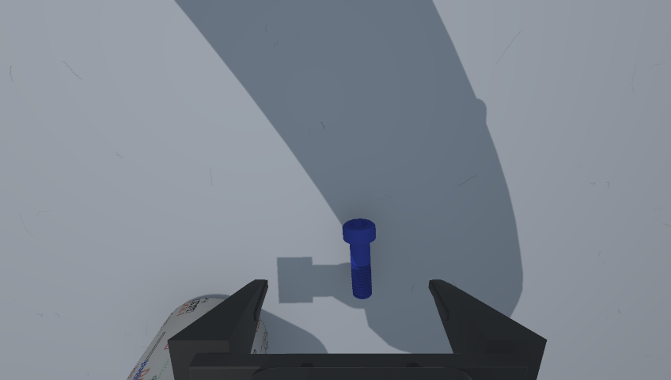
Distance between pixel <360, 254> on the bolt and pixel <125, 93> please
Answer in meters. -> A straight line from pixel <360, 254> on the bolt to pixel <125, 93> would be 0.146 m long.
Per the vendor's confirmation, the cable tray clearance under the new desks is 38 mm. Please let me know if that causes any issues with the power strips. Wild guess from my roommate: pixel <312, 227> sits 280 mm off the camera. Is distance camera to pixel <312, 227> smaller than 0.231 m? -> Yes.
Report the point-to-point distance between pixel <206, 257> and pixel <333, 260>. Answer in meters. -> From pixel <206, 257> to pixel <333, 260> it is 0.076 m.
